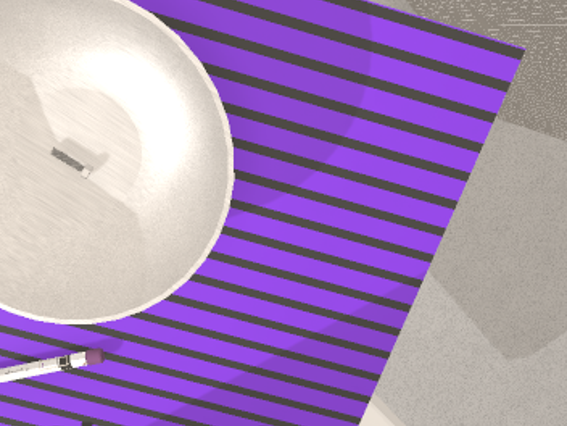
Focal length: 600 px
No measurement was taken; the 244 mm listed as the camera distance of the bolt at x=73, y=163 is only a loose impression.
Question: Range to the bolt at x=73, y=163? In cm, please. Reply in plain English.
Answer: The range from the camera to the bolt at x=73, y=163 is 33.5 centimetres.

